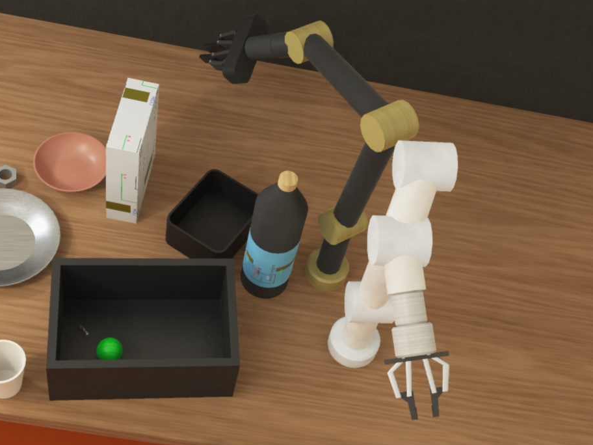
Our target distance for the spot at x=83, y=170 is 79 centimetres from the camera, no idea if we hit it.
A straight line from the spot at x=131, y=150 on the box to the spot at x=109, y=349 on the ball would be 33 centimetres long.
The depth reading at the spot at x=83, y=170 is 196 centimetres.
